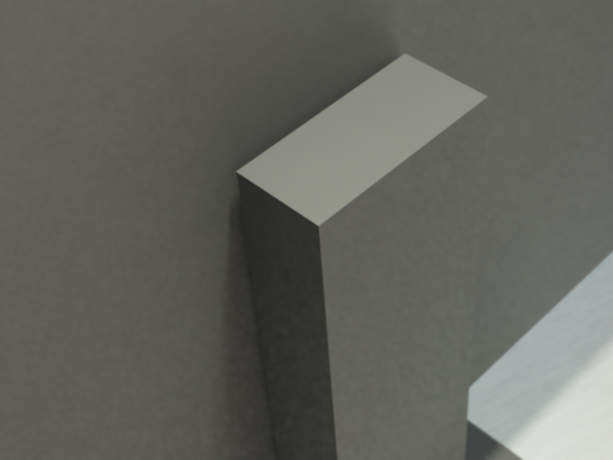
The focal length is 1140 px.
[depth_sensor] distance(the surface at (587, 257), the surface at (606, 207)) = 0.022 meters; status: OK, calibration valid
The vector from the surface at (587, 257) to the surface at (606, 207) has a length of 0.022 meters.
